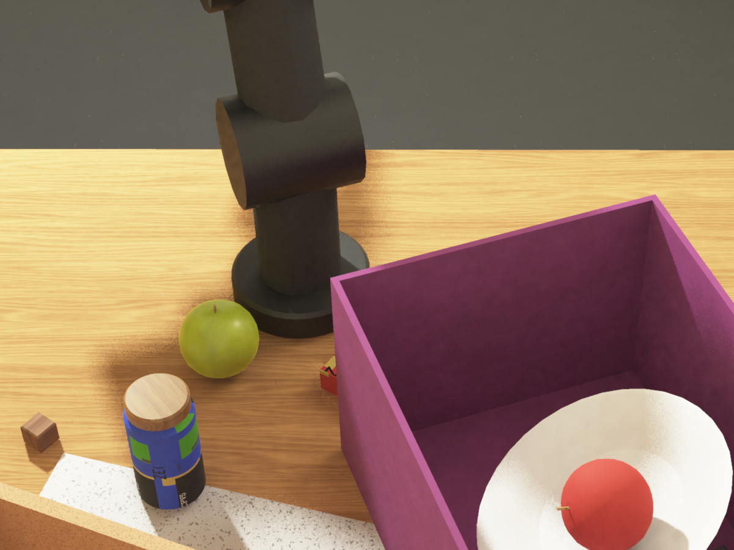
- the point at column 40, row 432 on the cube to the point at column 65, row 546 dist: 25 centimetres
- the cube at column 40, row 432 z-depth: 155 centimetres
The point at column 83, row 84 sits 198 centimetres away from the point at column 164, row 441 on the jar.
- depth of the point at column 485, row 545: 134 centimetres
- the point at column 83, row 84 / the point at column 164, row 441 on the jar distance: 198 centimetres
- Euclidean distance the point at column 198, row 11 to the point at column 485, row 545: 232 centimetres
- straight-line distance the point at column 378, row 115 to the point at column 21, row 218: 148 centimetres
